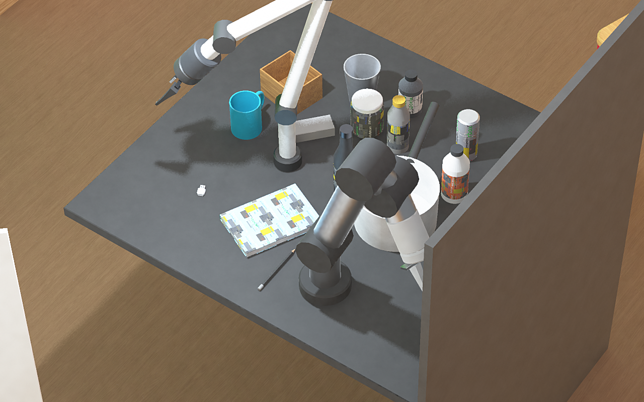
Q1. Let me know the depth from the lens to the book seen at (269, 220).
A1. Approx. 4.42 m

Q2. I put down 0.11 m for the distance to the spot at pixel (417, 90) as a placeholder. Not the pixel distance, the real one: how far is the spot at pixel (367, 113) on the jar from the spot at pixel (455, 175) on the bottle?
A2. Approx. 0.29 m

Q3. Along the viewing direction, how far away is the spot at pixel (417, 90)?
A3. Approx. 4.6 m

